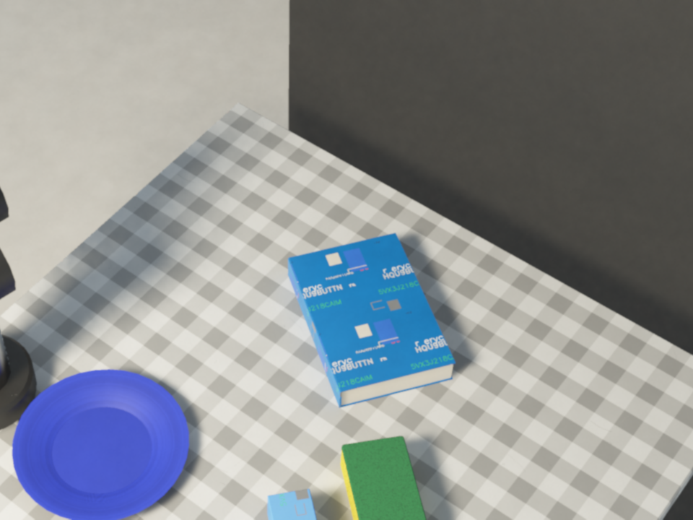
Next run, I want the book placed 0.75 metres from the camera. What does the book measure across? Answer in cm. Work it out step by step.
Distance ≈ 149.3 cm
Edge pixels: (313, 340), (425, 297)
Size in the image = √((425 − 313)² + (340 − 297)²) = 120 px
Focal length ≈ 1370 px
Physical size = distance × size in the image ÷ focal length = 149.3 × 120 ÷ 1370 = 13.1 cm
